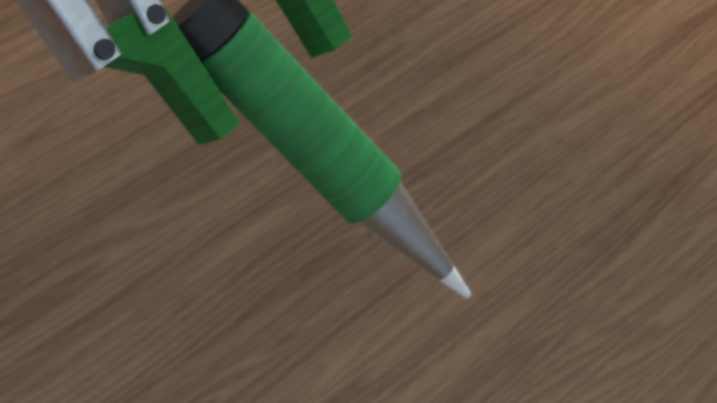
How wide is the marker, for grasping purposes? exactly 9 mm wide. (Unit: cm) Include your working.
Real size ≈ 0.9 cm (from the question)
No estimate is needed, so the answer is 0.9 cm.
